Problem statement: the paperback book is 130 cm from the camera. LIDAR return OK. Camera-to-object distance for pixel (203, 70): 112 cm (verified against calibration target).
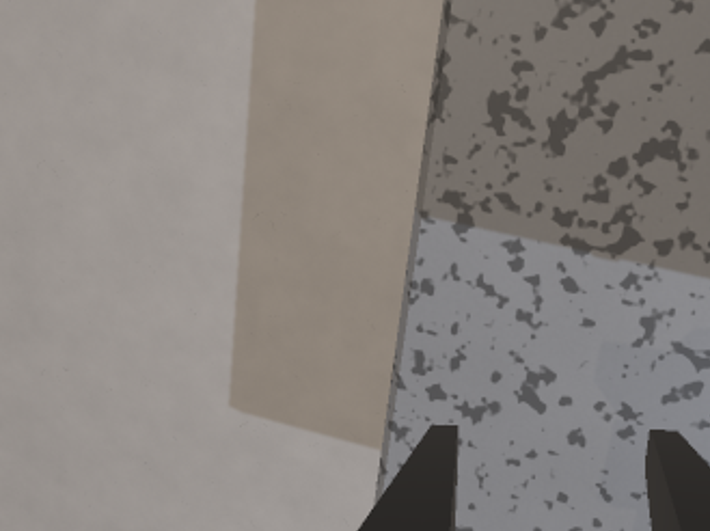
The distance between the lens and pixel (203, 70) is 112 cm.
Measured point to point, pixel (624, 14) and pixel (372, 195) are 94.7 cm apart.
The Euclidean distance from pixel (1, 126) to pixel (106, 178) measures 13.8 cm.
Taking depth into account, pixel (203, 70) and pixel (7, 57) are 23.7 cm apart.
